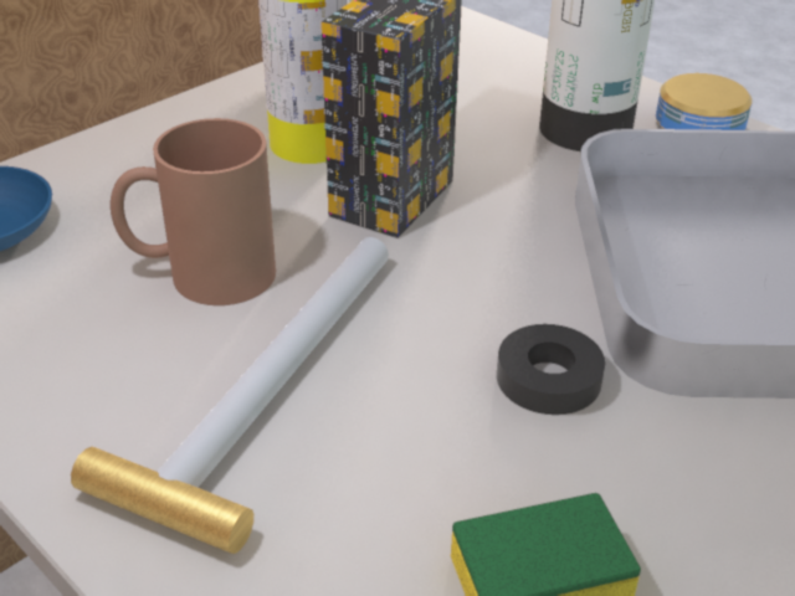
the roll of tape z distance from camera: 27 inches.
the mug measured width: 5 inches.
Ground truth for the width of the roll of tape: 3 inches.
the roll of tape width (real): 3 inches.
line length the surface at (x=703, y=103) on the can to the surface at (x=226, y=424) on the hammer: 24 inches.
